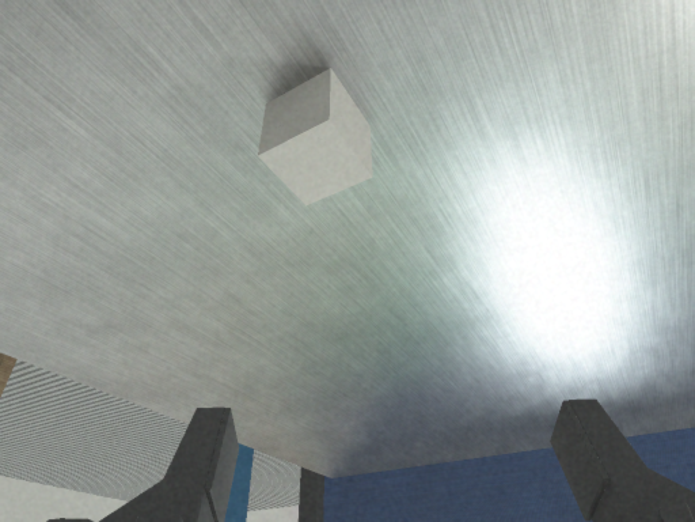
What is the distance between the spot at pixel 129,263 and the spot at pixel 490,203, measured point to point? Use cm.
19.3 centimetres
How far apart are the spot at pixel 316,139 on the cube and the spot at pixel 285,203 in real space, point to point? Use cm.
7.1 centimetres
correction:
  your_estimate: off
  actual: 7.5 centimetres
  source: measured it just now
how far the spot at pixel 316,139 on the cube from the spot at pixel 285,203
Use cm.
7.5 centimetres
